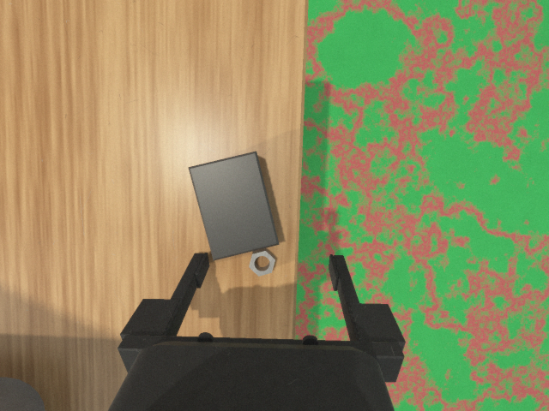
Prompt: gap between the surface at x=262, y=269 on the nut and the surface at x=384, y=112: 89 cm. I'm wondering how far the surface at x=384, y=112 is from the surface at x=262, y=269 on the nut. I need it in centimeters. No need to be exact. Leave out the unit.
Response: 89

